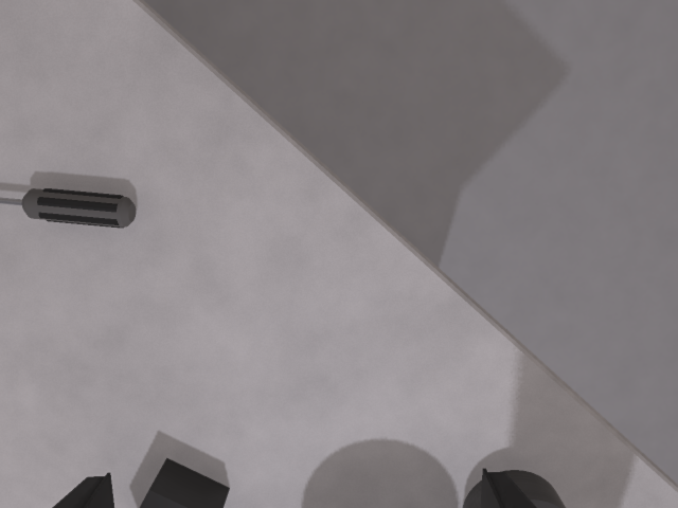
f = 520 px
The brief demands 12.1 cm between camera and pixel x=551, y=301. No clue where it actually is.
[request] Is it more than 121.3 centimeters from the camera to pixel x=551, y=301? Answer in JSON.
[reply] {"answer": false}
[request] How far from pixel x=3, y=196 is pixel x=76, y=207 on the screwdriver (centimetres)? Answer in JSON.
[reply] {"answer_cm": 5.1}
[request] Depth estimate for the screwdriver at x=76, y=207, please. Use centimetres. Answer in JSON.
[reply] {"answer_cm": 26.7}
